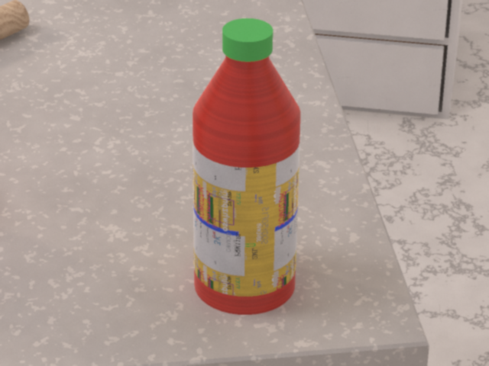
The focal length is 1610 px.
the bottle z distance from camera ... 96.5 cm
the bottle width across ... 6.5 cm
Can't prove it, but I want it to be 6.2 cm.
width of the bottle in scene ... 6.5 cm
